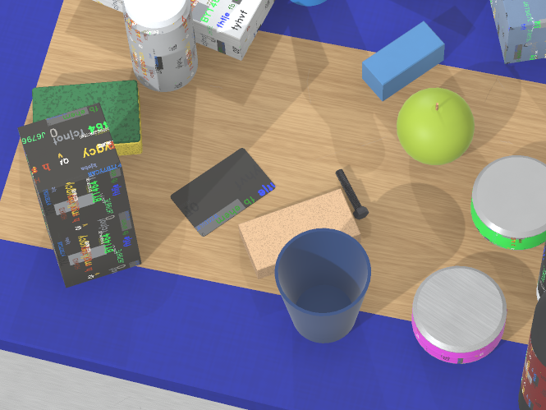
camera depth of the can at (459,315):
2 m
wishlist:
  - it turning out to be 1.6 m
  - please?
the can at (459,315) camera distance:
2 m
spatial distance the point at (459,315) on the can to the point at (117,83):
0.4 m
